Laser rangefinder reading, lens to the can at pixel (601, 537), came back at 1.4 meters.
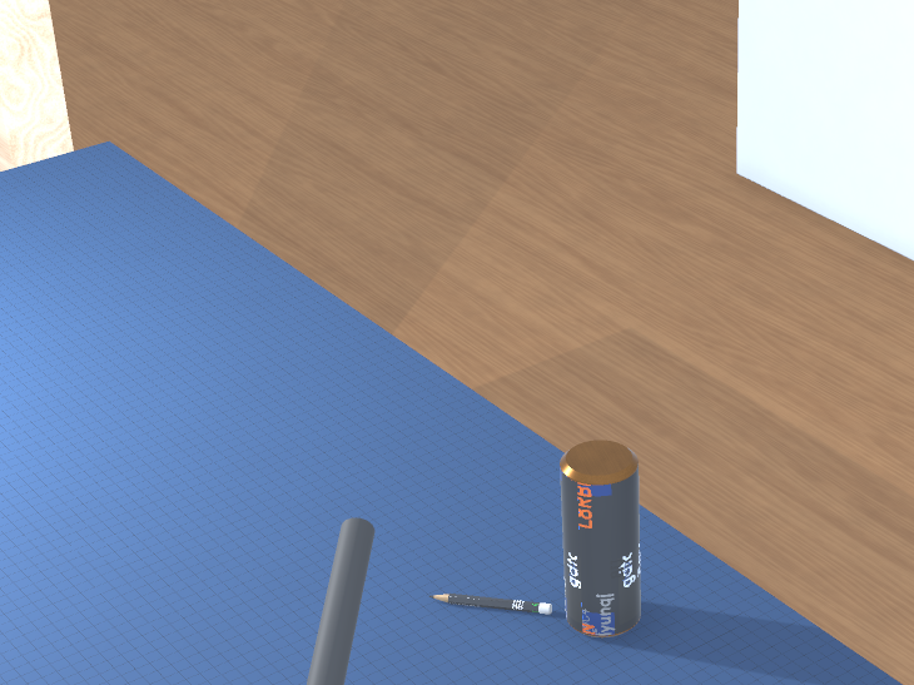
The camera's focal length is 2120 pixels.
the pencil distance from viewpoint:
1.5 meters
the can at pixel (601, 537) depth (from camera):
1.4 meters
